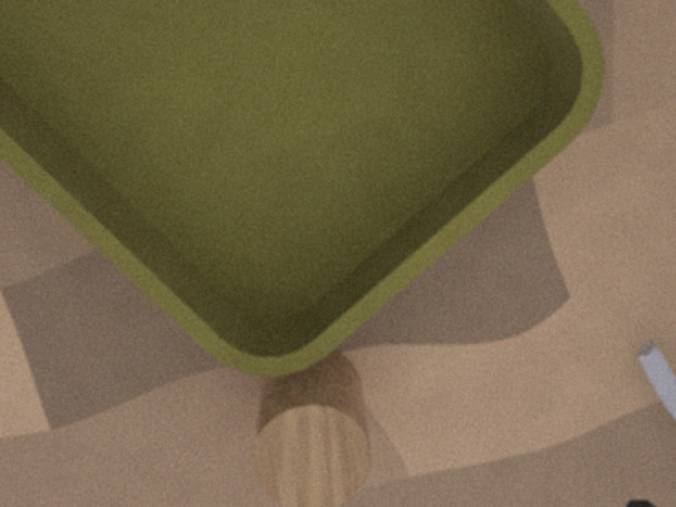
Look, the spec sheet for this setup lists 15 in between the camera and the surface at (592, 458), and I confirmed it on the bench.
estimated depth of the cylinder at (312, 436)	12 in.
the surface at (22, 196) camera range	13 in.
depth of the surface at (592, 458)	15 in.
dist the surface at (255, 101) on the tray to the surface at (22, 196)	4 in.
